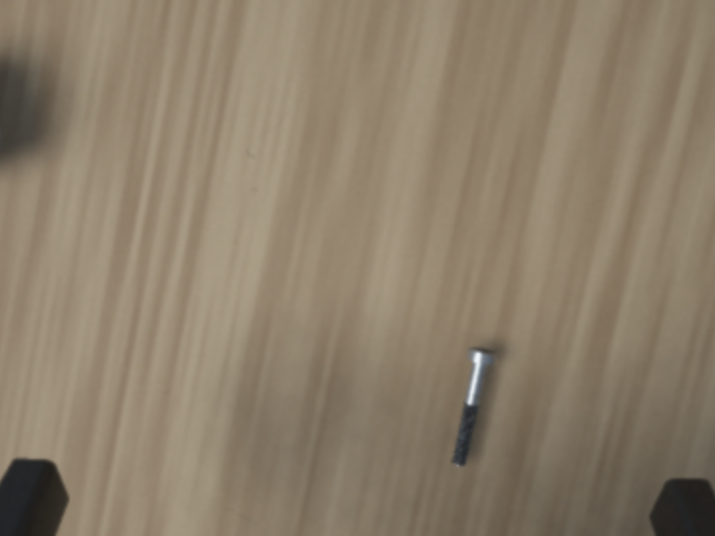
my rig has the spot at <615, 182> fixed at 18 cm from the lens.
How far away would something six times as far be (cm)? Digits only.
108
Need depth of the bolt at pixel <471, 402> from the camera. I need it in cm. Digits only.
18.2
